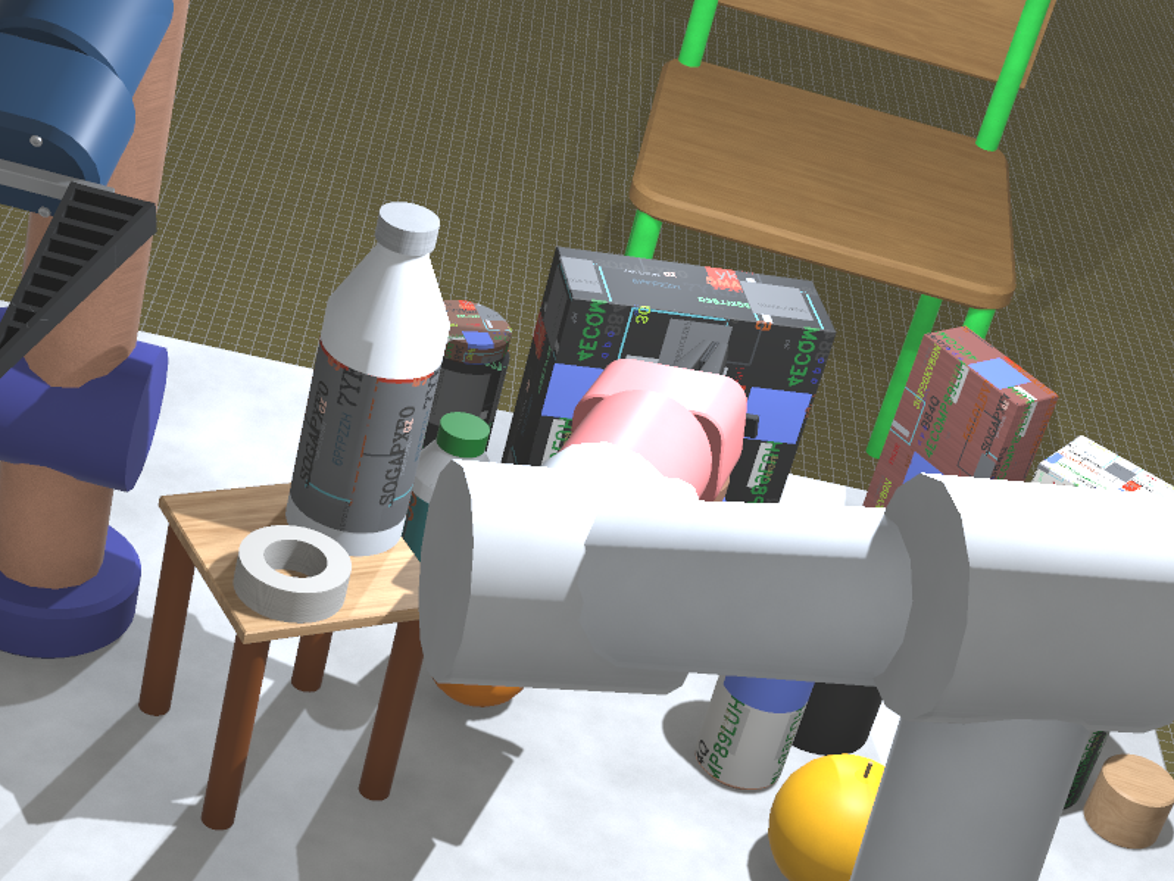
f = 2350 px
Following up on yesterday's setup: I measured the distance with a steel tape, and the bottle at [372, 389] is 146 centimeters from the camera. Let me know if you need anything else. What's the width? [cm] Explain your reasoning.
Distance ≈ 146.0 cm, as given
Opposite edges: (316, 364), (435, 391)
Span in the image = sqrt((435 - 316)^2 + (391 - 364)^2) = 122 px
Actual span = distance * span in the image / focal length = 146.0 * 122 / 2350 = 7.6 cm
